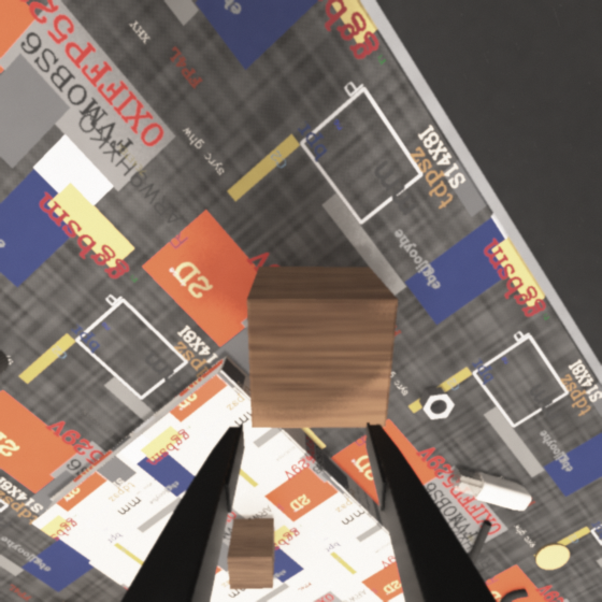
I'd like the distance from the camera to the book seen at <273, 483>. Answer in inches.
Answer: Maybe 8.8 inches.
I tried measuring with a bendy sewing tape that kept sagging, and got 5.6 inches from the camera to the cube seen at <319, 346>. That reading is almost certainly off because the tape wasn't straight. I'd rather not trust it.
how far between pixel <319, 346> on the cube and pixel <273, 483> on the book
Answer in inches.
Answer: They're about 4.6 inches apart.
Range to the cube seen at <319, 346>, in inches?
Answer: Approximately 6 inches.
